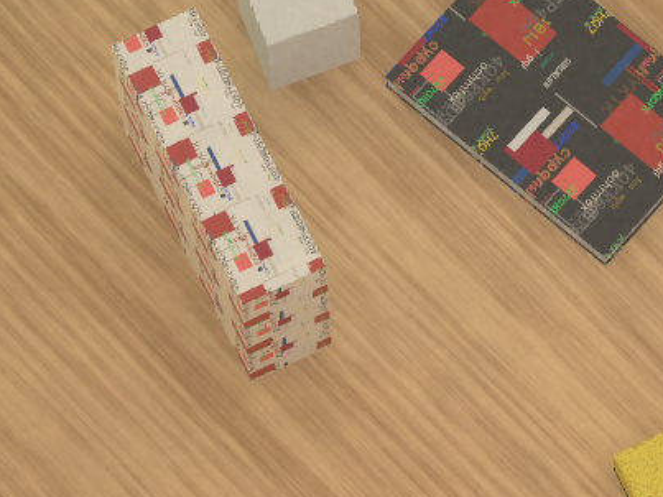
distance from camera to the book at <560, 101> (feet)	13.8
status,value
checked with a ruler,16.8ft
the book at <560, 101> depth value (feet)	16.8
